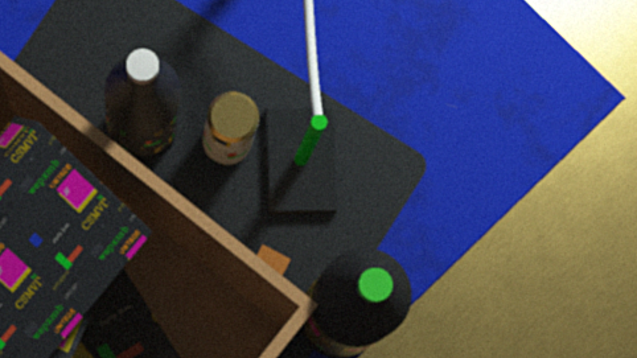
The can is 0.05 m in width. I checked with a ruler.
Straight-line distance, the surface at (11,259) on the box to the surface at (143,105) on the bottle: 0.2 m.
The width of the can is 0.05 m.
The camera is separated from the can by 1.88 m.
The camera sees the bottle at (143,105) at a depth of 1.79 m.
